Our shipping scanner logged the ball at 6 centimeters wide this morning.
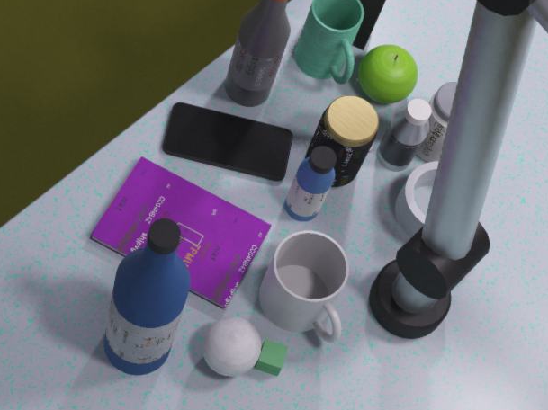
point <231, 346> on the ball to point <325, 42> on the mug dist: 39 centimeters
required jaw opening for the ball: 6 centimeters
